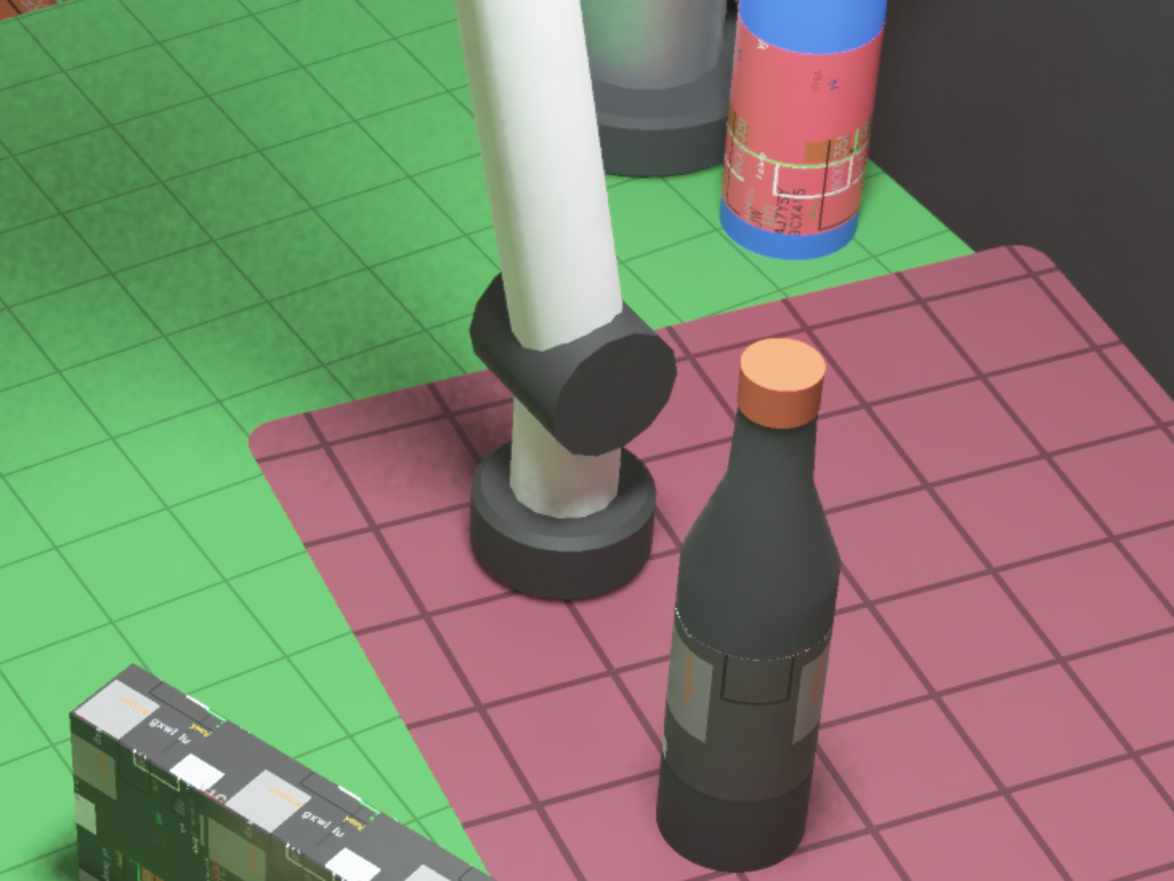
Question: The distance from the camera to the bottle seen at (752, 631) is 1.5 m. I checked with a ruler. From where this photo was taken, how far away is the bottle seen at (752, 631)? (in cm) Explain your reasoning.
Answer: Distance from the camera = 150.0 cm (as stated)
So the depth is 150.0 cm.
